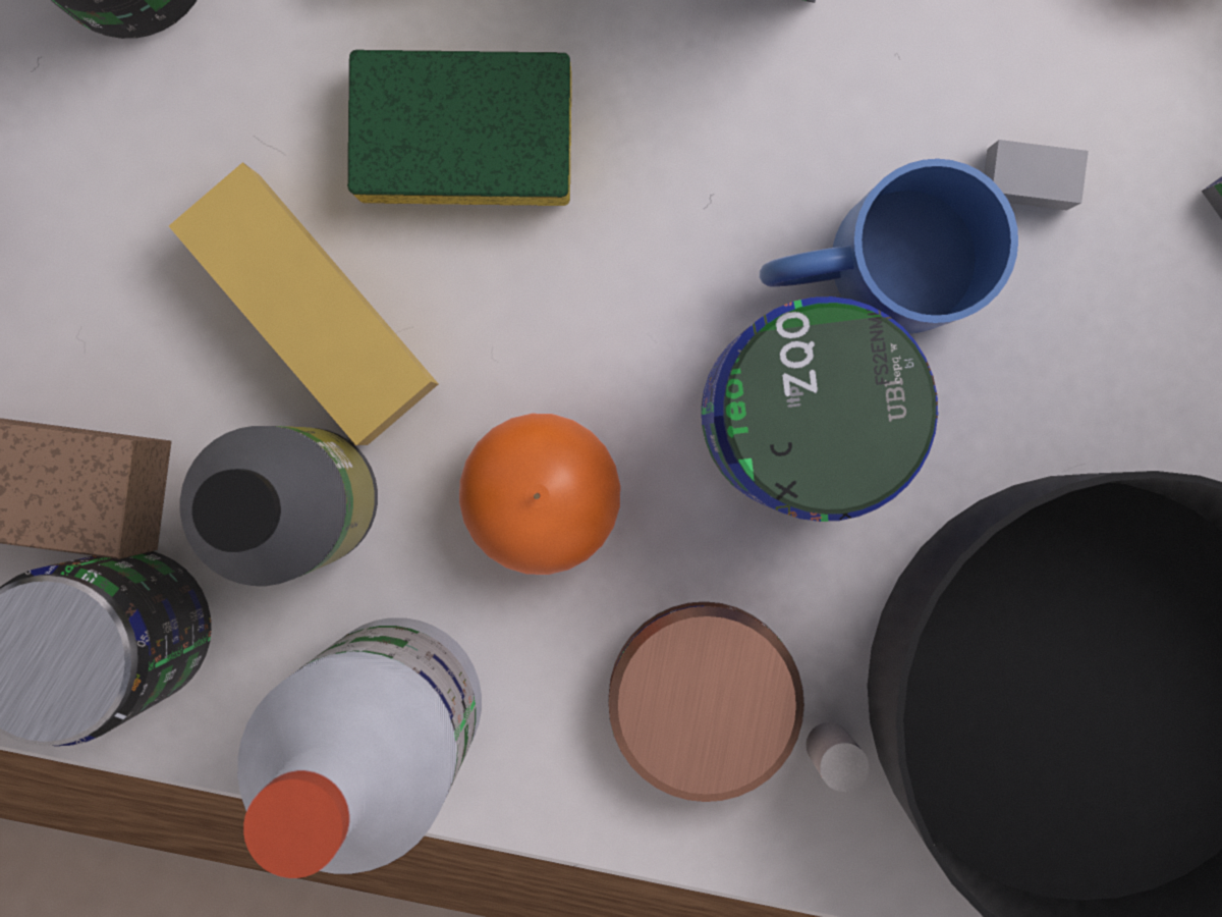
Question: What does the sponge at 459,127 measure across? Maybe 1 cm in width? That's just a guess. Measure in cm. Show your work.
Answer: Depth ≈ 88.5 cm
Endpoints: (458, 204), (460, 51)
Size in the image = √((460 − 458)² + (204 − 51)²) = 153 px
Focal length ≈ 2050 px
Actual size = depth × size in the image / focal length = 88.5 × 153 / 2050 = 6.6 cm
